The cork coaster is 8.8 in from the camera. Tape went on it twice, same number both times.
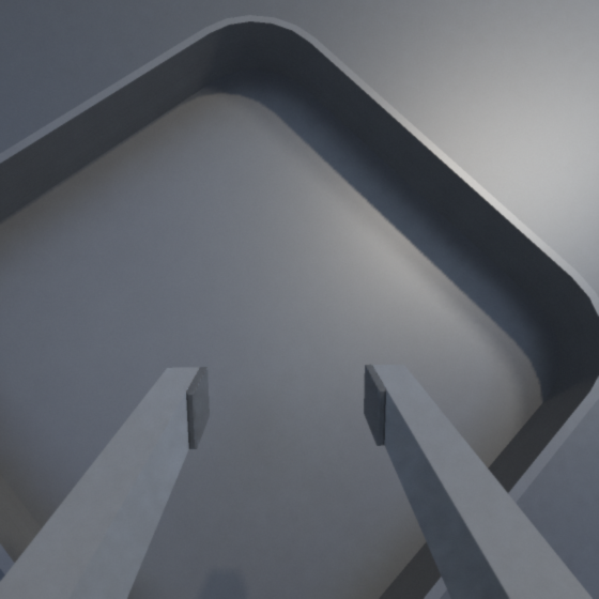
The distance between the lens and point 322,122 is 10 in.
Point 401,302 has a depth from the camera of 8.9 in.
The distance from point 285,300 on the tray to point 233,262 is 1.2 in.
